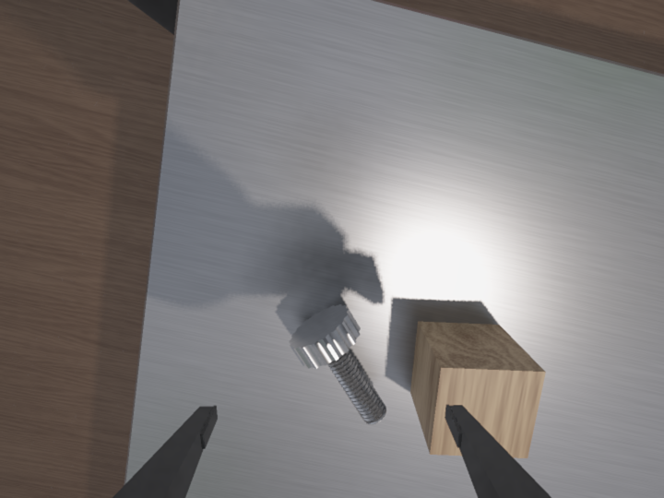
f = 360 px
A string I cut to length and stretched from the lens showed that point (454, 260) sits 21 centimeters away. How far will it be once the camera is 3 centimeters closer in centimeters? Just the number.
18
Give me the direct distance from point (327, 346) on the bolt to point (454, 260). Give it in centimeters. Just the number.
8.9
